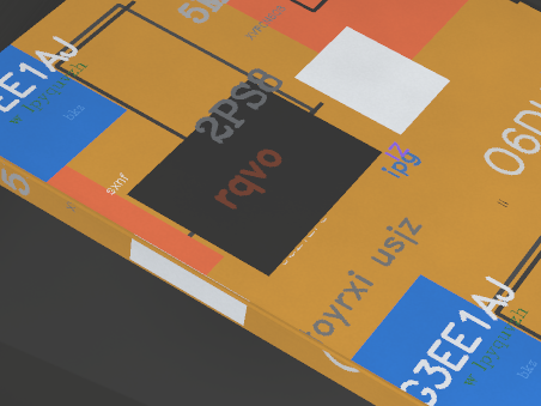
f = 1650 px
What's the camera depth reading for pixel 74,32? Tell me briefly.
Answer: About 50 cm from the camera.
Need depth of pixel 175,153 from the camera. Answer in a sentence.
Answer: It's about 47 cm away.
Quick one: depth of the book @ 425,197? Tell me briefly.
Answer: 47 cm.
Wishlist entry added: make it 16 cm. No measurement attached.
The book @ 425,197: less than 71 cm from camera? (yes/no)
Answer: Yes.
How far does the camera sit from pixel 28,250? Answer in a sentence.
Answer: It's about 56 cm away.
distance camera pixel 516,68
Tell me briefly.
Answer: Looks like 51 cm.
